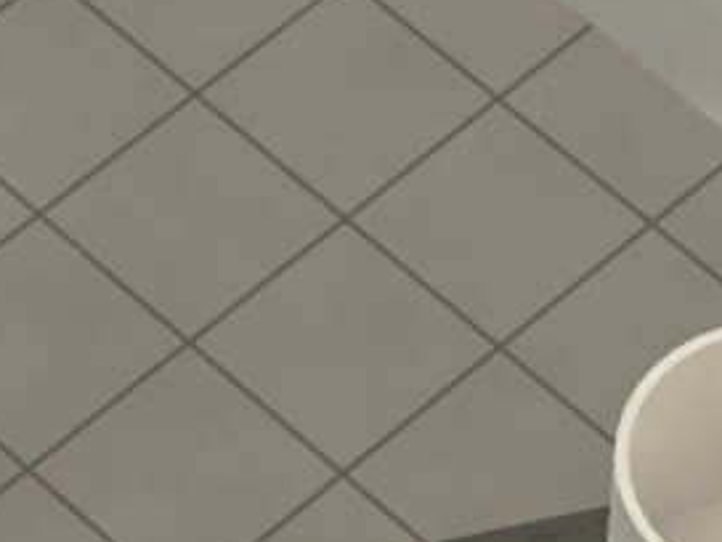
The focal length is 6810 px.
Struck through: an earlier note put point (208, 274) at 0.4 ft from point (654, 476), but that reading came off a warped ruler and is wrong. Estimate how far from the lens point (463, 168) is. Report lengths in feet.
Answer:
5.9 ft
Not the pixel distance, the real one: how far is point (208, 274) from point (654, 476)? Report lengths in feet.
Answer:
0.5 ft
